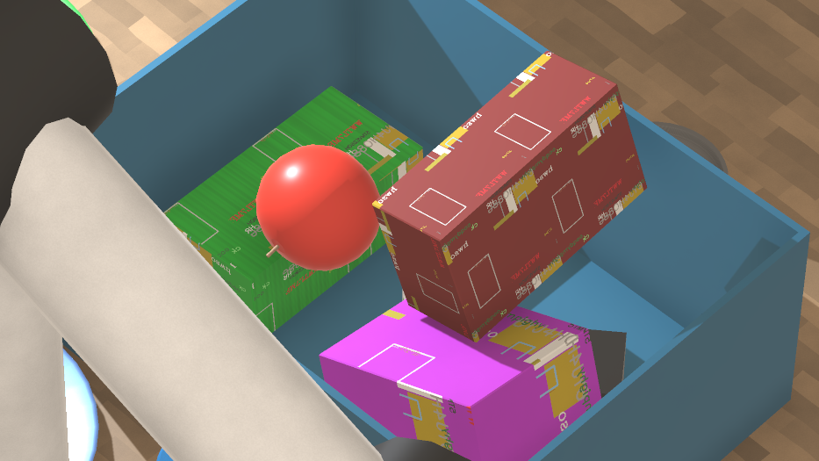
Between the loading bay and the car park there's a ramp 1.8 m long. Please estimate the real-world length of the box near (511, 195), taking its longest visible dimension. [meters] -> 0.18
